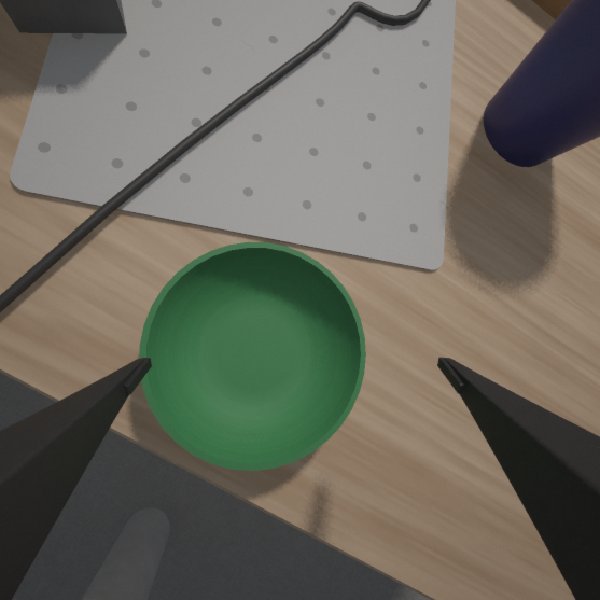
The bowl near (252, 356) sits 0.19 metres from the camera.
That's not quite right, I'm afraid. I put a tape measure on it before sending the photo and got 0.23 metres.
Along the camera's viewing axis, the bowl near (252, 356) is 0.23 metres out.
